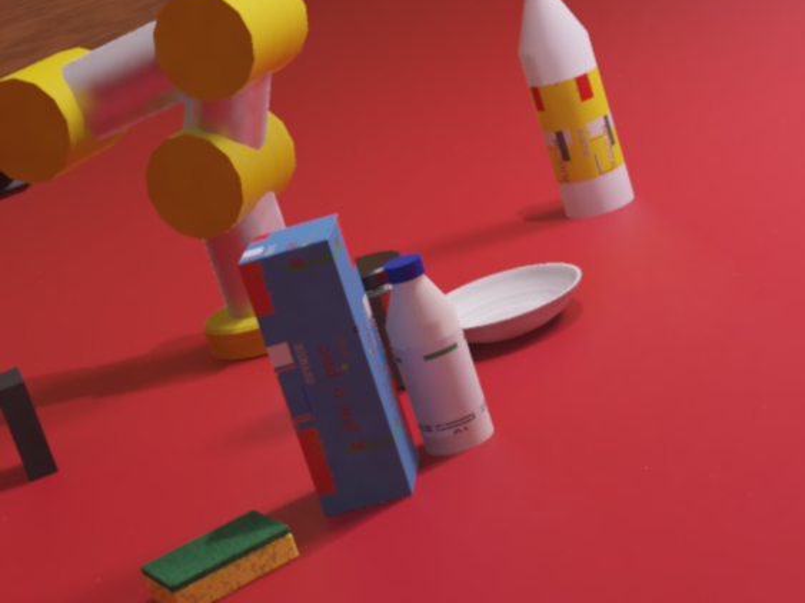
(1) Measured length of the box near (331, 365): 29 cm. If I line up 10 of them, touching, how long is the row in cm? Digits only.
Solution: 290
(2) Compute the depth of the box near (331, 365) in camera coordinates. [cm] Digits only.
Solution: 179
